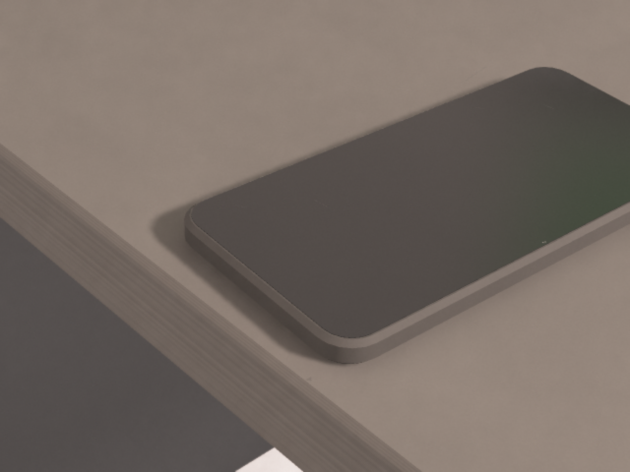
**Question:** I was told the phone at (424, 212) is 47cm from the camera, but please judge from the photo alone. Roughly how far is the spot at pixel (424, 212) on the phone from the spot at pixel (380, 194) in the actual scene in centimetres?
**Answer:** 1.5

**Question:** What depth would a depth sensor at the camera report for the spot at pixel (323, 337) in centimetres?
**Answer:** 31.8

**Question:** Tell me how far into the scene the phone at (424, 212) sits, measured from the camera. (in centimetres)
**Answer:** 36.2

